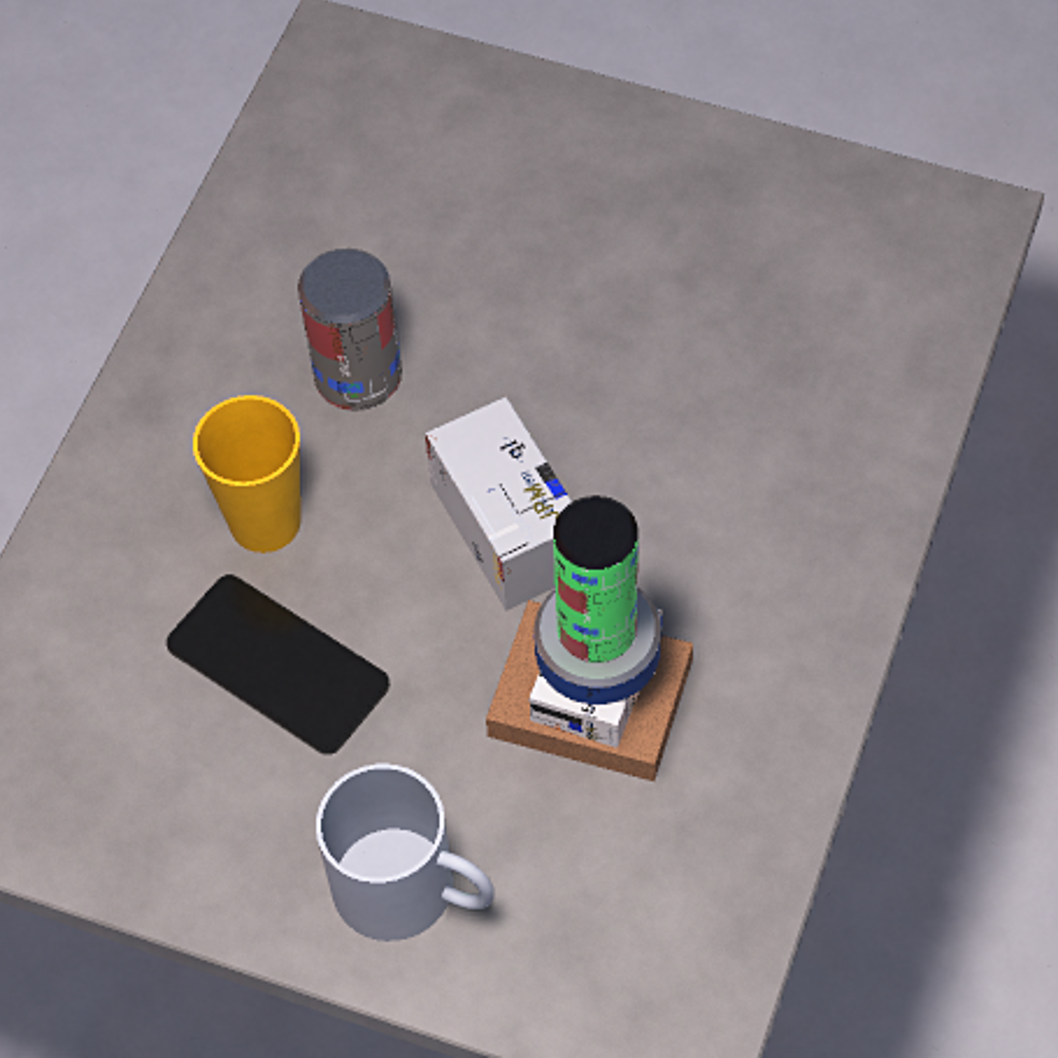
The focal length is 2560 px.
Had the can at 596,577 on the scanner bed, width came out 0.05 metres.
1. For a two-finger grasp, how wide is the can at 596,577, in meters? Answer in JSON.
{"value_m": 0.05}
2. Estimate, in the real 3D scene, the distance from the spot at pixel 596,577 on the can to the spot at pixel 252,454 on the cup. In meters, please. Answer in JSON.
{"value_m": 0.36}
